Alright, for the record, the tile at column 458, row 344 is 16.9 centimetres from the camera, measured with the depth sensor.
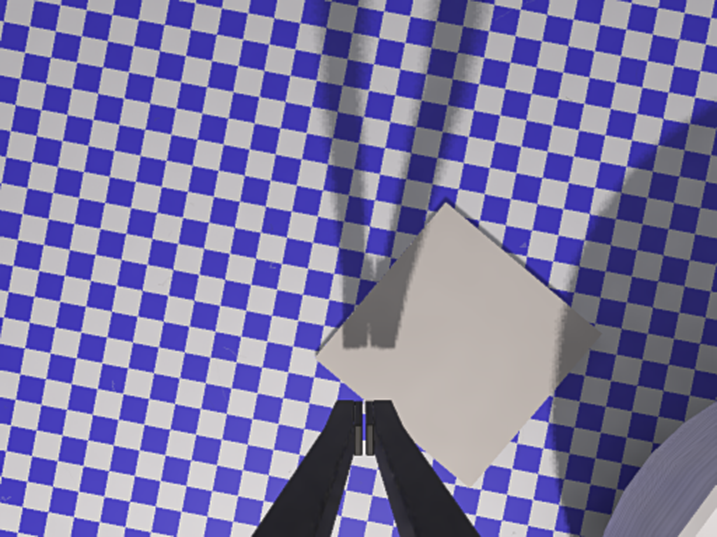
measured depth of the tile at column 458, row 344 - 16.9 centimetres.
